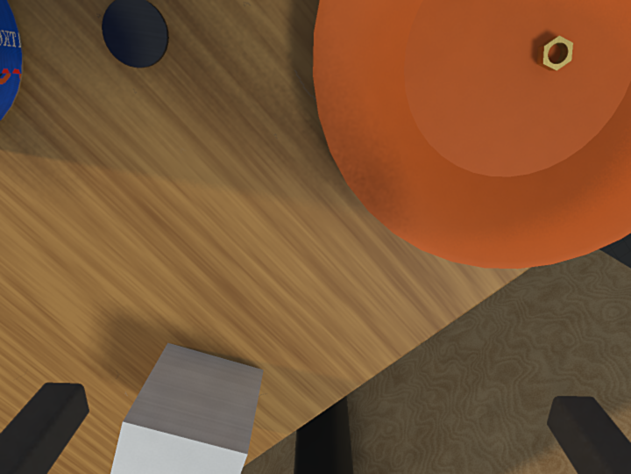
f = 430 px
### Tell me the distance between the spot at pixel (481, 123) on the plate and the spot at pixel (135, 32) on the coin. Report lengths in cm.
13 cm.

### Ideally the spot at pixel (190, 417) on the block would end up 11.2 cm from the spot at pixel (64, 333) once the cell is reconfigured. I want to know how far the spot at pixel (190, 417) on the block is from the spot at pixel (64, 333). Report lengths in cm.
7.9 cm.

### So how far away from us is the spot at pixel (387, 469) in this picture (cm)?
61 cm.

